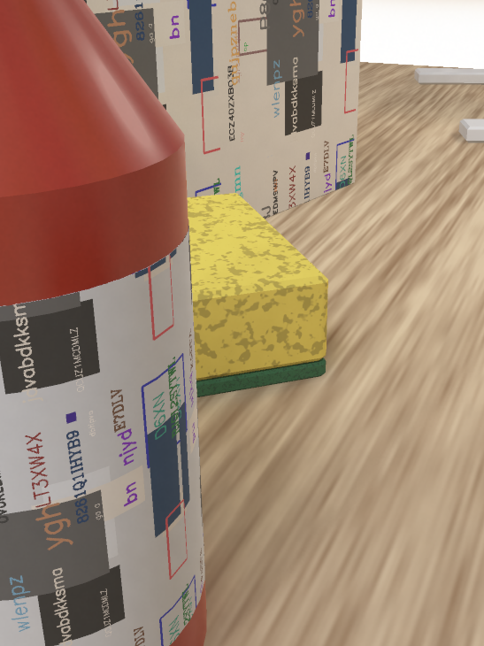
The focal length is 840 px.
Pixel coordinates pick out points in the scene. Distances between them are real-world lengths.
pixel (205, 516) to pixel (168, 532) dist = 2.8 inches
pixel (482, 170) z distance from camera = 21.5 inches
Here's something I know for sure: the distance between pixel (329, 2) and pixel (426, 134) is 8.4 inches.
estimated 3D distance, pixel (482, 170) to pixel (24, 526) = 18.7 inches
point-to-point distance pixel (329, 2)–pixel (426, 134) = 8.4 inches
